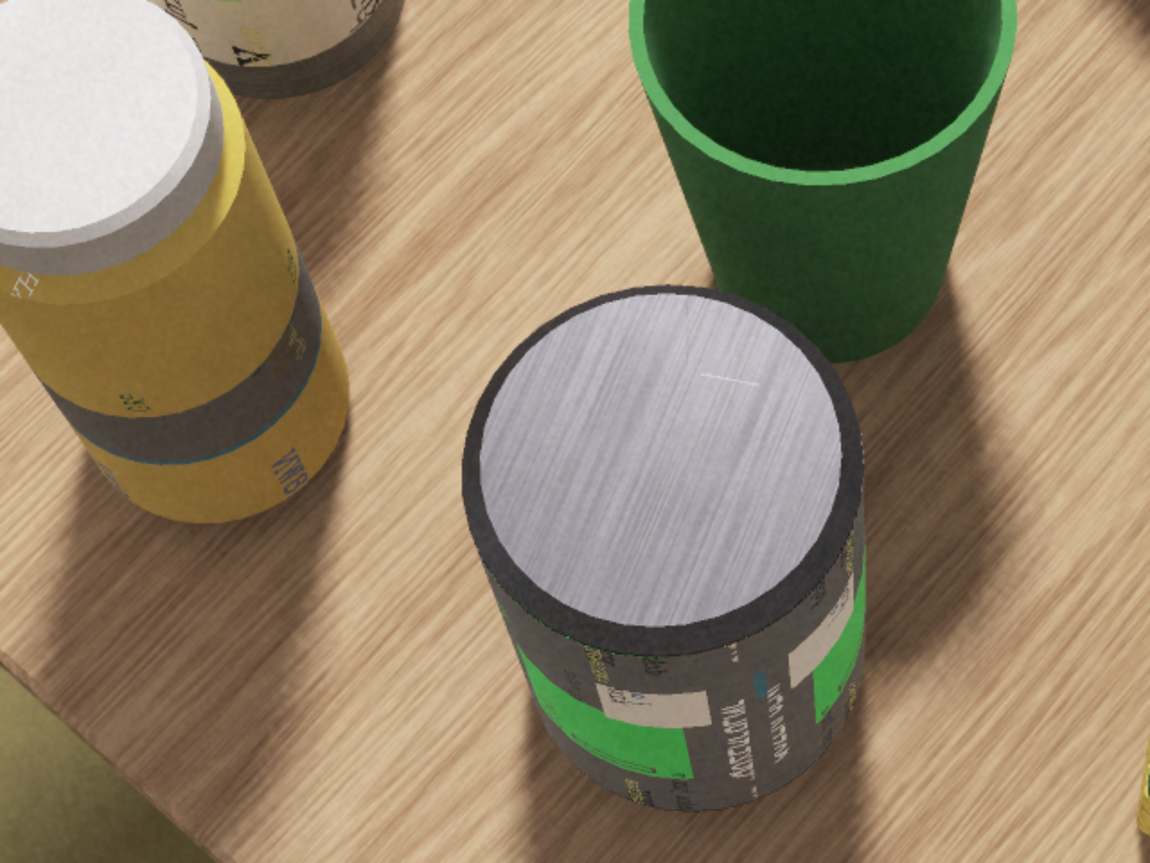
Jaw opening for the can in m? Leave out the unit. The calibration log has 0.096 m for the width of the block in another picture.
0.071
